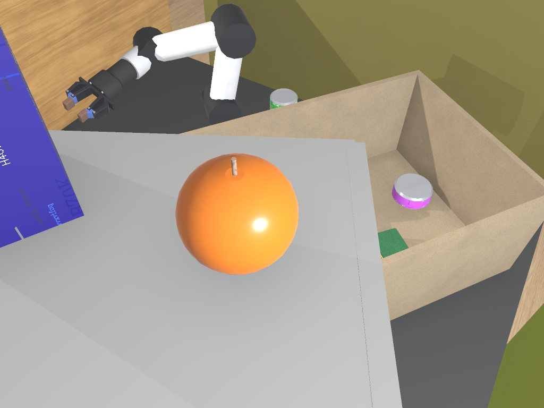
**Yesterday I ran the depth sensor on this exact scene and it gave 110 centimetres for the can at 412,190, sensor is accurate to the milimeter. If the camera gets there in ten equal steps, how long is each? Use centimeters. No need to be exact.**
11 centimetres

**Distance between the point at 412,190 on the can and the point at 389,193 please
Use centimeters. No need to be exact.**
6 centimetres

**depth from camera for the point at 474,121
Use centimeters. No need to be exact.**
96 centimetres

